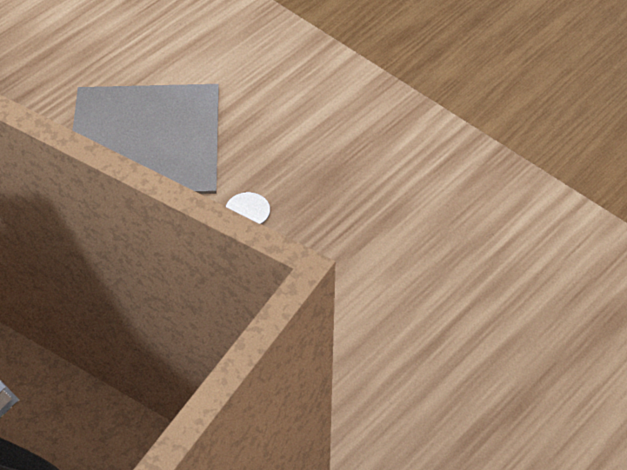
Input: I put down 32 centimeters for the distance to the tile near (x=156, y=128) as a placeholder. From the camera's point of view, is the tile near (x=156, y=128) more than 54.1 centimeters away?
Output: yes
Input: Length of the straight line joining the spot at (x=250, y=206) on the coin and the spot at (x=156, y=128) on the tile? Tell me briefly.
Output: approx 7.8 centimeters
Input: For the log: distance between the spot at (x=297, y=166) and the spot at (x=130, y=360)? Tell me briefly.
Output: Roughly 17.2 centimeters.
